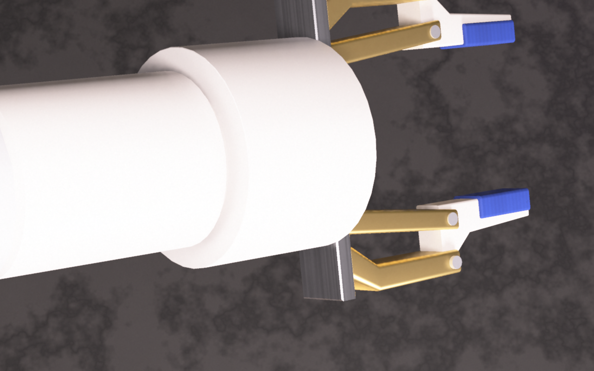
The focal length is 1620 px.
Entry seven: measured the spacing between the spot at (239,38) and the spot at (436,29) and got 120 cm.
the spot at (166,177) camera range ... 49 cm.
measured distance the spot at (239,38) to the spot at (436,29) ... 120 cm.
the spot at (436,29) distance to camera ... 59 cm.
